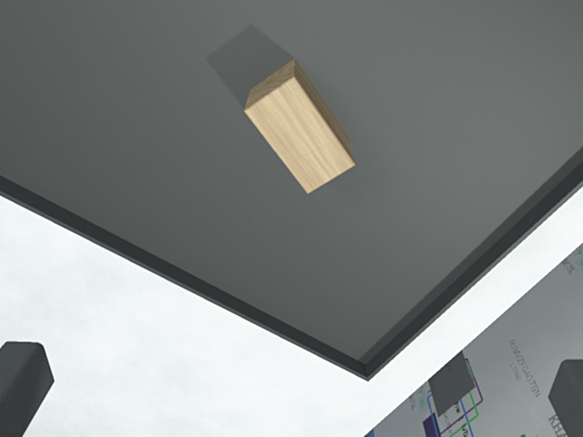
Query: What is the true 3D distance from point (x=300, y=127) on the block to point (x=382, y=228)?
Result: A string stretched from point (x=300, y=127) on the block to point (x=382, y=228) would measure 0.094 meters.
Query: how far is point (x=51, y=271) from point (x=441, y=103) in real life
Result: As the crow flies, point (x=441, y=103) to point (x=51, y=271) is 0.25 meters.
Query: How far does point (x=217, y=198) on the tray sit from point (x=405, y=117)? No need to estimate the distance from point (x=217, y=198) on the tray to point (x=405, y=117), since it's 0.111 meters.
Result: The vector from point (x=217, y=198) on the tray to point (x=405, y=117) has a length of 0.111 meters.
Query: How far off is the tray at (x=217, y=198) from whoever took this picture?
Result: The distance between the lens and the tray at (x=217, y=198) is 0.283 meters.
